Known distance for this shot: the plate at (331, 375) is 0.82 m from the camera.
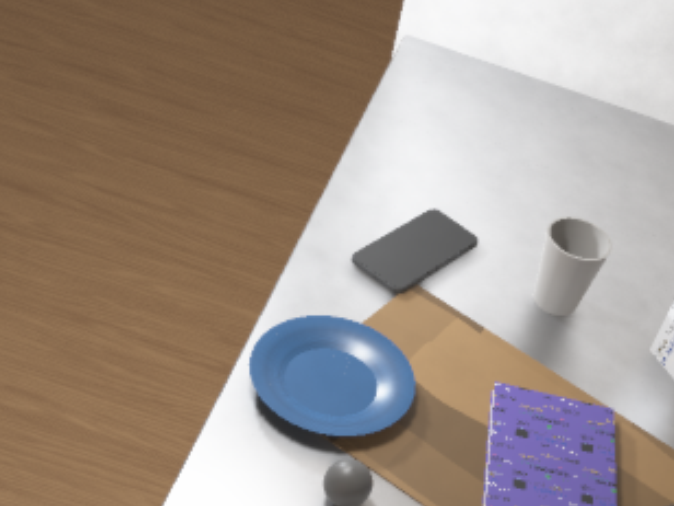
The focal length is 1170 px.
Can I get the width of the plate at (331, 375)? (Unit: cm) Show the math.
Depth = 82.0 cm (from the question)
Edge pixels: (250, 375), (412, 375)
Size in pixels = 412 − 250 = 162 px
Actual size = depth × size in pixels / focal length = 82.0 × 162 / 1170 = 11.4 cm
